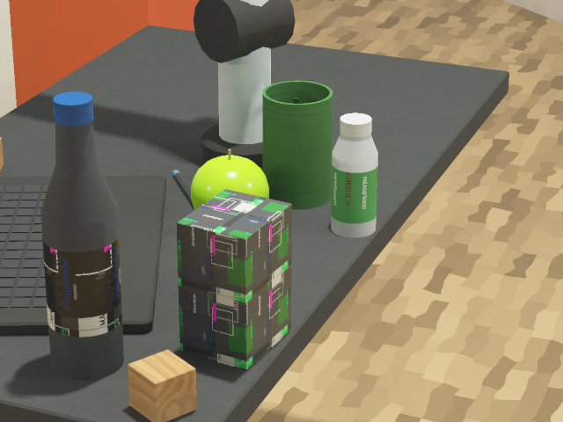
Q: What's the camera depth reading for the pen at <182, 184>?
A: approximately 1.586 m
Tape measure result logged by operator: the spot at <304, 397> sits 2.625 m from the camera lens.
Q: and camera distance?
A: 2.625 m
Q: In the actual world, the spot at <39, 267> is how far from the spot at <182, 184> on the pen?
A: approximately 0.238 m
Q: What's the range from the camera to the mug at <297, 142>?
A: approximately 1.515 m
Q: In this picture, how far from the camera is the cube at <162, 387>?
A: approximately 1.168 m
